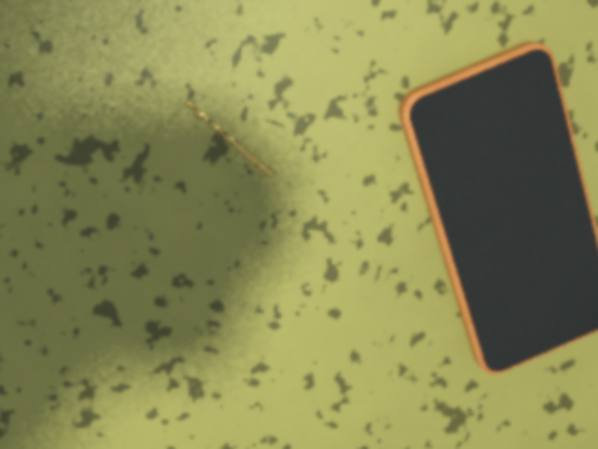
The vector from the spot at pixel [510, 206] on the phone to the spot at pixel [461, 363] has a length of 0.08 m.
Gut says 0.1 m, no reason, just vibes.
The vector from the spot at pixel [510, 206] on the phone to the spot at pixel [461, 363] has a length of 0.08 m.
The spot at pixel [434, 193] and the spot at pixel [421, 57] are 0.059 m apart.
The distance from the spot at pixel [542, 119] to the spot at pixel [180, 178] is 0.158 m.
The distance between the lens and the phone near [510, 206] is 0.49 m.
